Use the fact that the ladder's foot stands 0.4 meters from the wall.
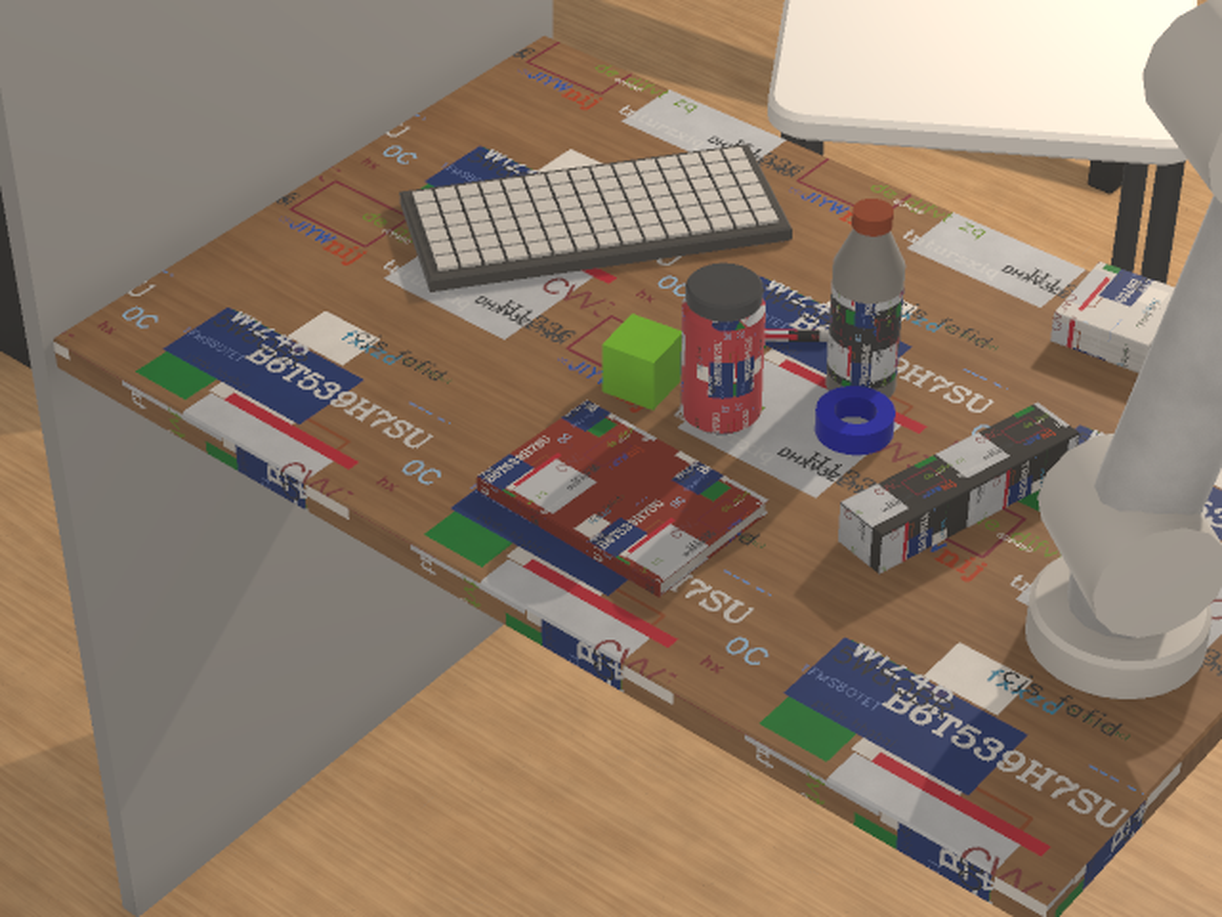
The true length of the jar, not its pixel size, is 0.13 meters.
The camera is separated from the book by 2 meters.
